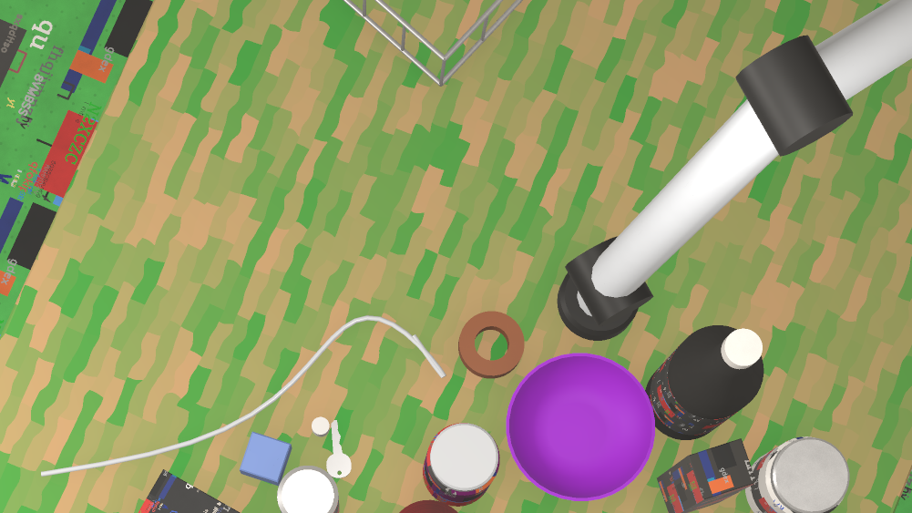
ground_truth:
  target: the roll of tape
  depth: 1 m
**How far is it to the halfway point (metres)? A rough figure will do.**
0.5 m.

